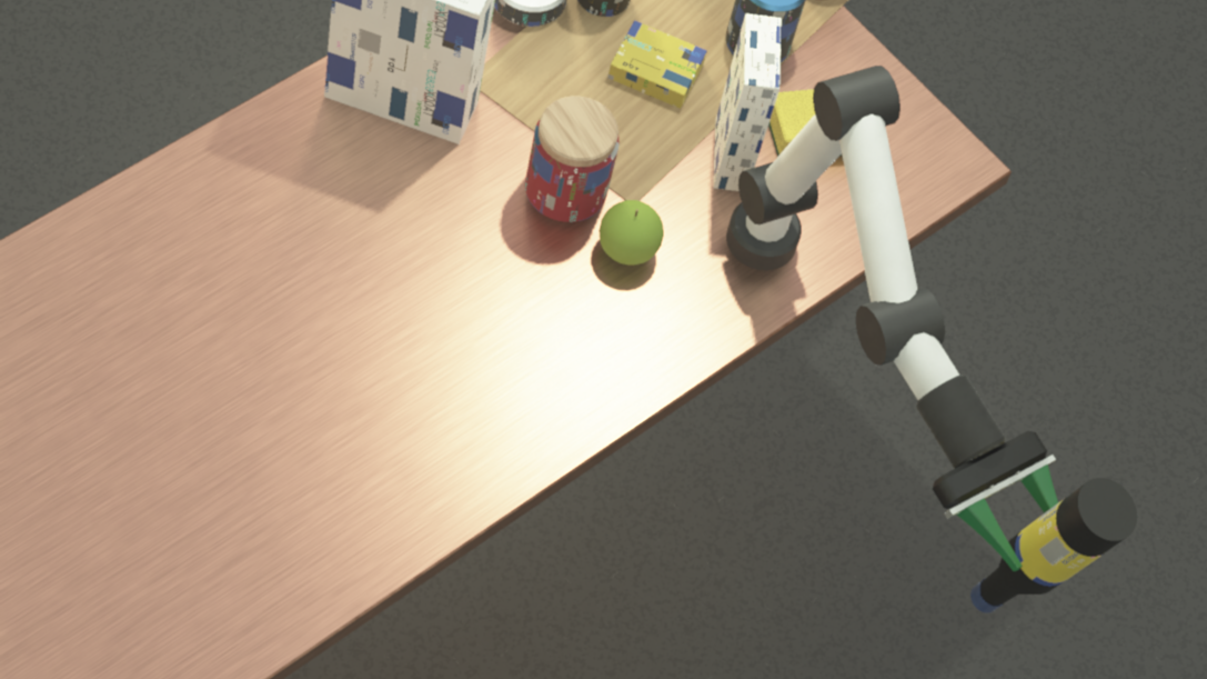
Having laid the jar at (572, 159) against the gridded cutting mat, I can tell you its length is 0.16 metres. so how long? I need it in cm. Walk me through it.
Actual size ≈ 16.0 cm (from the question)
Answer: 16.0 cm
